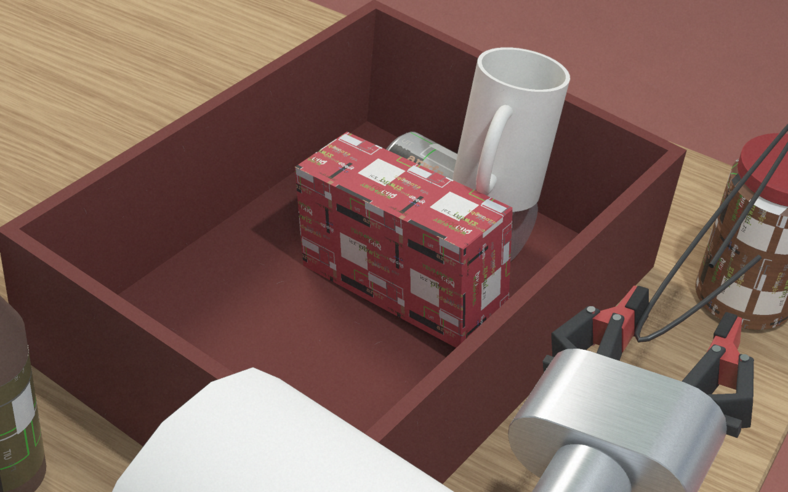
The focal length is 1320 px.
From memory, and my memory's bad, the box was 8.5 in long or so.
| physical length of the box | 6.8 in |
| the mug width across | 2.6 in |
